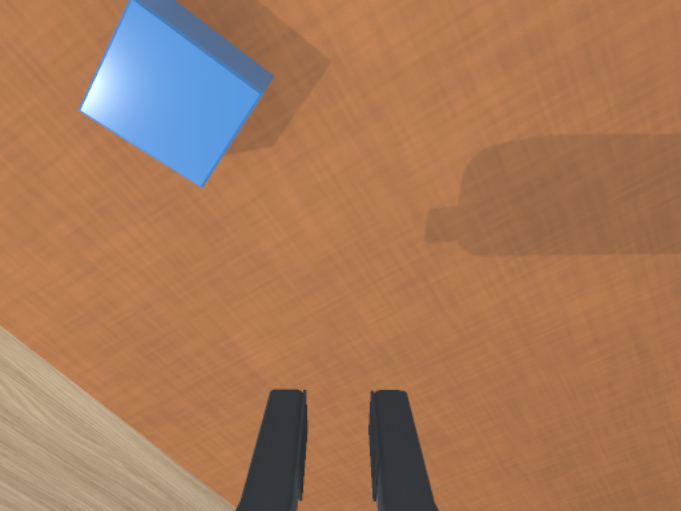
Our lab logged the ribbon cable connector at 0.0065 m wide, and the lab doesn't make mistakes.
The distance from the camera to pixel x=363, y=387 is 0.24 m.
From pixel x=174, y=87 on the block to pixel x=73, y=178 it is 0.08 m.
